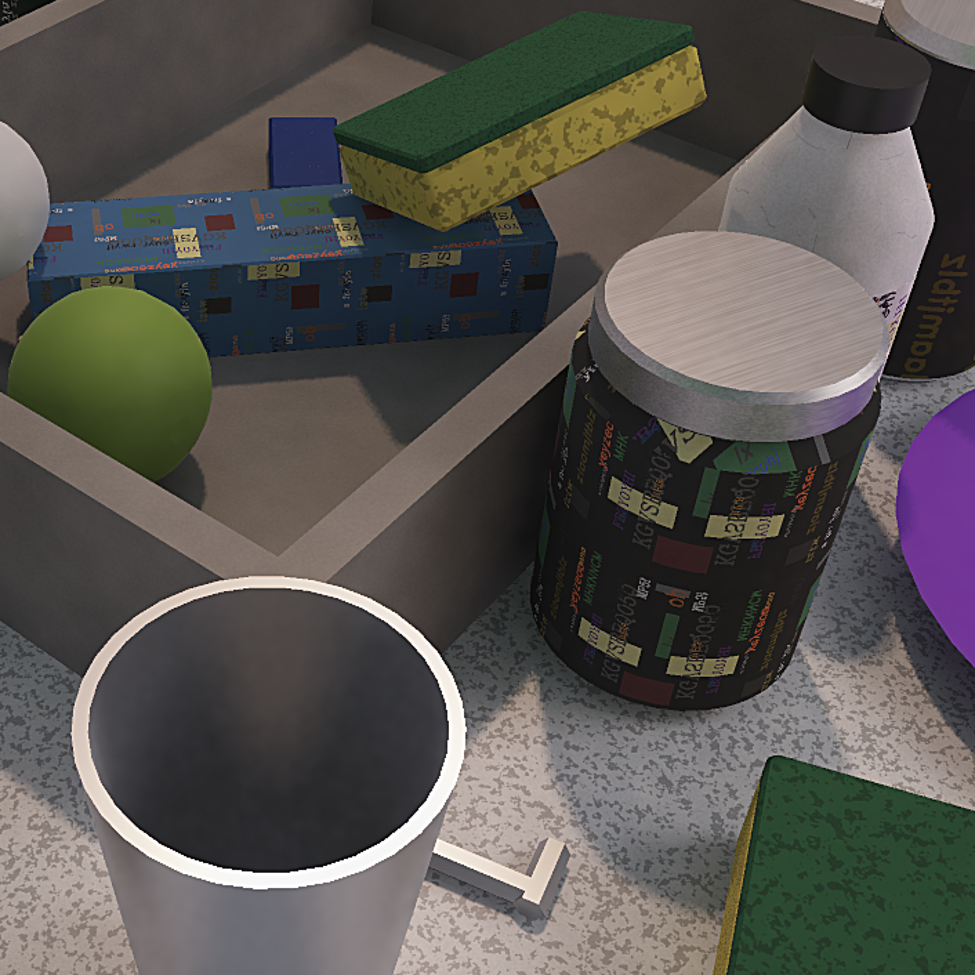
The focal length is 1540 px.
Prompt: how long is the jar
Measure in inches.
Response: Approx. 5 inches.

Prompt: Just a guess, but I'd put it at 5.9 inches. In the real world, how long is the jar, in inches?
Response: Approx. 5 inches.

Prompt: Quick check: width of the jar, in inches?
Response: Approx. 2.9 inches.

